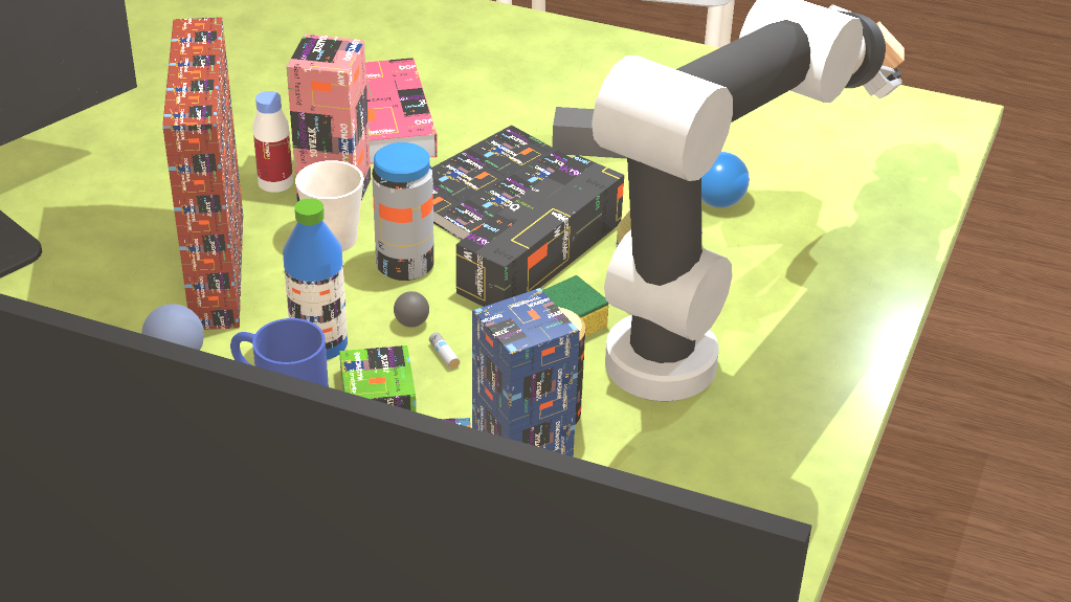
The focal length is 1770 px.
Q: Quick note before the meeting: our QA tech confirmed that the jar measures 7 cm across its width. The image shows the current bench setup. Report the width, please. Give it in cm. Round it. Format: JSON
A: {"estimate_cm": 7}
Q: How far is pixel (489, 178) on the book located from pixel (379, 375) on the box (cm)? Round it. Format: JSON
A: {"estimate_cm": 43}
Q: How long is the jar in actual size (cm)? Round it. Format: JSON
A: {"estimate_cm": 17}
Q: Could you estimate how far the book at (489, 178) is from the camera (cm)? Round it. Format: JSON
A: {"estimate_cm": 231}
